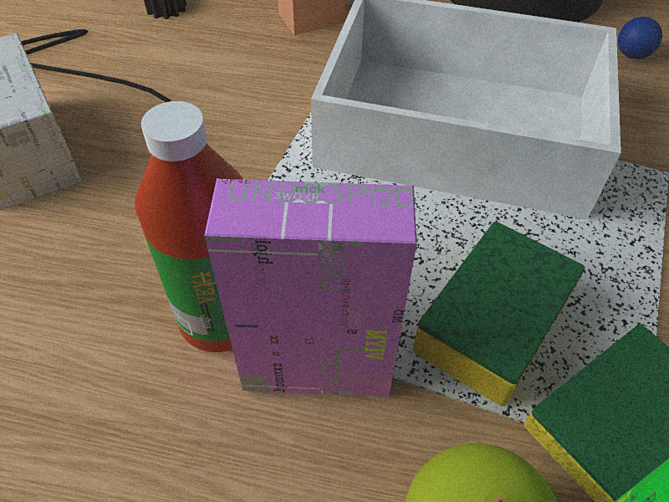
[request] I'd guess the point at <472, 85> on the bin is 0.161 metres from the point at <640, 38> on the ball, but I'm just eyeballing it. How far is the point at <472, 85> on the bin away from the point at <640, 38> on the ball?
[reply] 0.175 metres
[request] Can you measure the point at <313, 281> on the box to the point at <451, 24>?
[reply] 0.368 metres
